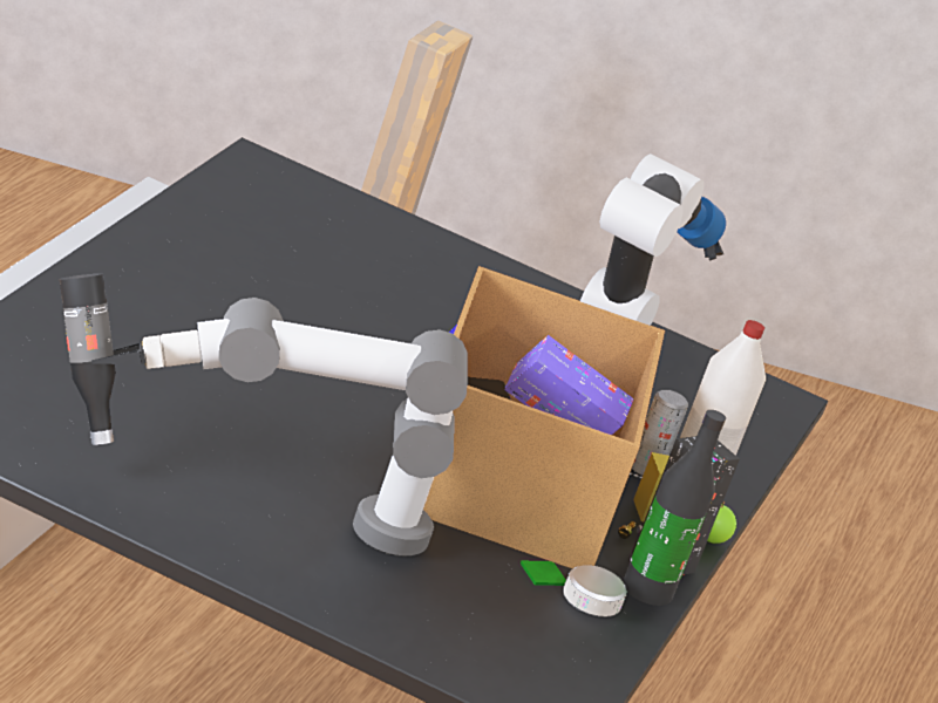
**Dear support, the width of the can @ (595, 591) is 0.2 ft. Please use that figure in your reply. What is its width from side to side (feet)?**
0.2 ft

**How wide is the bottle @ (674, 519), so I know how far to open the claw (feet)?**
~0.2 ft

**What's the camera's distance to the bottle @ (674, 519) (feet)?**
~10.3 ft

